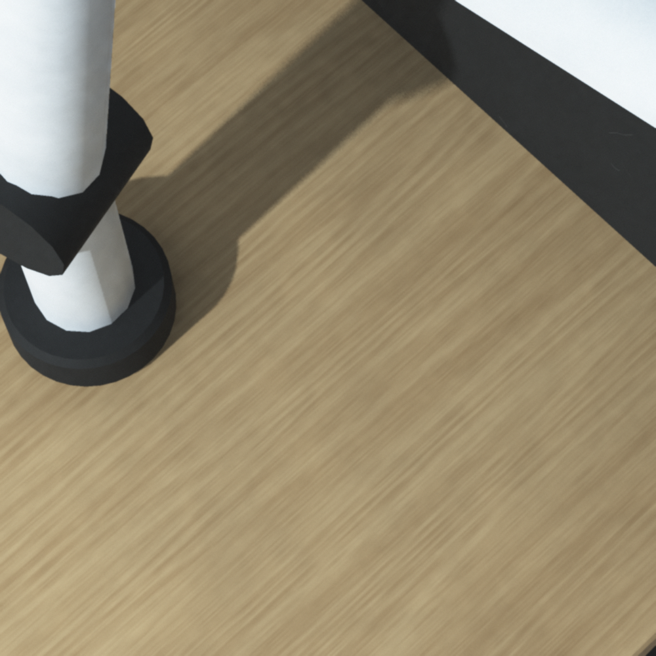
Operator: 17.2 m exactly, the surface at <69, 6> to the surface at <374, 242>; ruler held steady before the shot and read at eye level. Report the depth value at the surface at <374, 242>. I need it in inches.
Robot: About 50.7 inches.
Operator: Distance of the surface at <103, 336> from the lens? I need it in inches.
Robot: About 48.5 inches.
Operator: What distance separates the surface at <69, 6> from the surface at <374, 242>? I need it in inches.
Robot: It looks closer to 17.2 inches, so I'd double-check that 17.2 m.
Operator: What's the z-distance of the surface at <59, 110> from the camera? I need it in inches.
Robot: About 38.2 inches.
